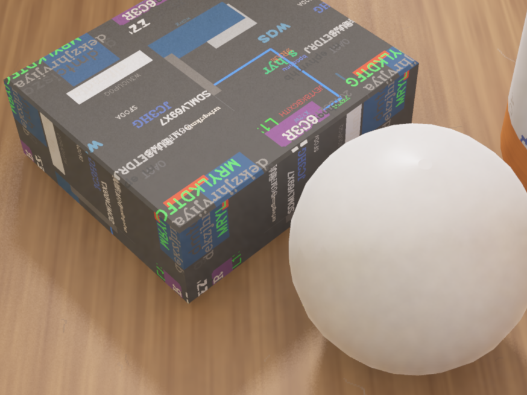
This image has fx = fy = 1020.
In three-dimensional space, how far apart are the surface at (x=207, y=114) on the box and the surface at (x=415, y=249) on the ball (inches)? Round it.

approx. 3 inches

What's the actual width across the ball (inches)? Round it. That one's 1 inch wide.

1 inch

